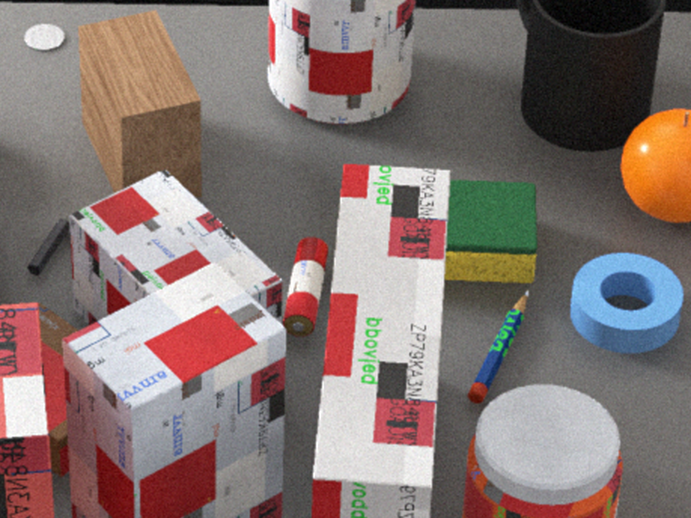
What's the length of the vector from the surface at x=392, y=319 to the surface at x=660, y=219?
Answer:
33 cm.
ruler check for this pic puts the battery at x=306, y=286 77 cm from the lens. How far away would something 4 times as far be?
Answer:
308 cm.
